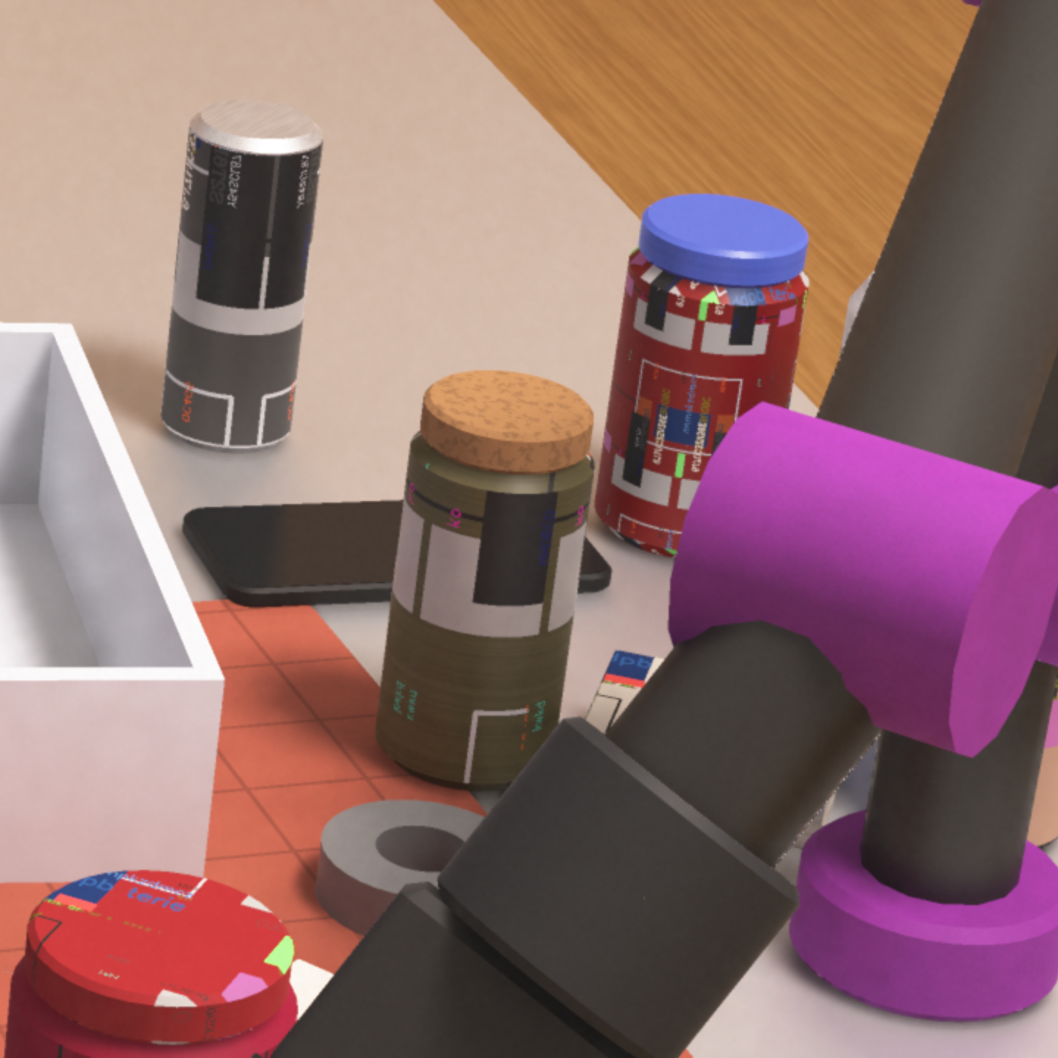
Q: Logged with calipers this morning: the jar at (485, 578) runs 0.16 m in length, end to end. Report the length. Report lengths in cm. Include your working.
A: Physical span = 16.0 cm (as stated)
No estimate is needed, so the answer is 16.0 cm.
